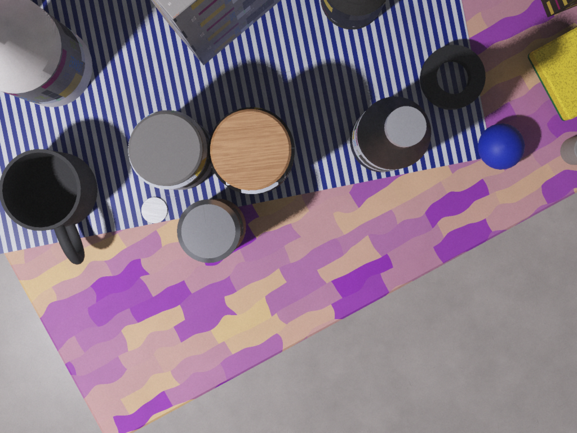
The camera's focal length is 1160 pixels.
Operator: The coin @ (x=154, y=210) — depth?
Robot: 109.8 cm
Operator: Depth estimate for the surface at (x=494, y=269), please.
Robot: 185.1 cm
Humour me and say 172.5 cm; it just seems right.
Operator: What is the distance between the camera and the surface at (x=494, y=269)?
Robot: 185.1 cm
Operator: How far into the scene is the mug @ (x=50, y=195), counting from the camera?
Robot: 109.6 cm
